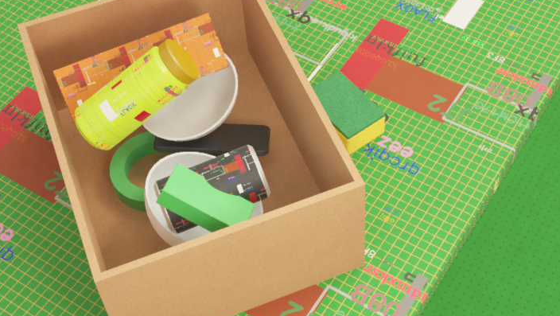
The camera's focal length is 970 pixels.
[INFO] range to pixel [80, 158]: 130.9 centimetres
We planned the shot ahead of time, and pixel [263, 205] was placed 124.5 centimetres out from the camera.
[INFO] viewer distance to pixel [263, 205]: 124.5 centimetres
